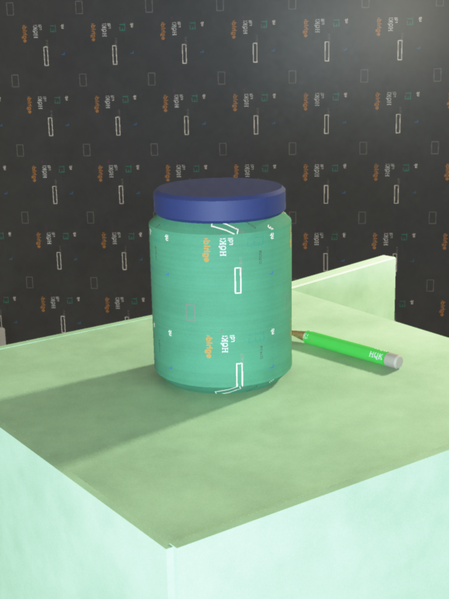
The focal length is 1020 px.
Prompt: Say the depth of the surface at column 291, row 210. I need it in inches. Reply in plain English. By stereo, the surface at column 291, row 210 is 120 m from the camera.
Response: Roughly 118.6 inches. The 120 m figure must have the wrong number or unit.

